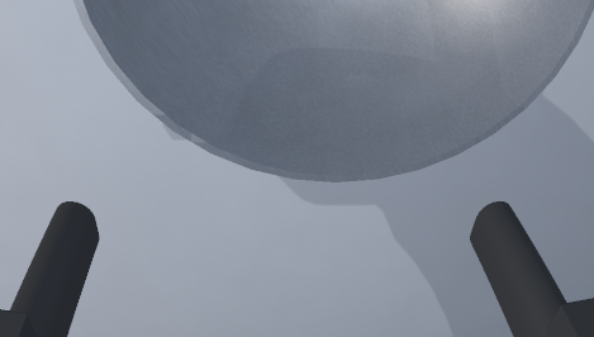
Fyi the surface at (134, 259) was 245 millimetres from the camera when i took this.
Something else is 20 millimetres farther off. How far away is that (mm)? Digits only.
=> 265
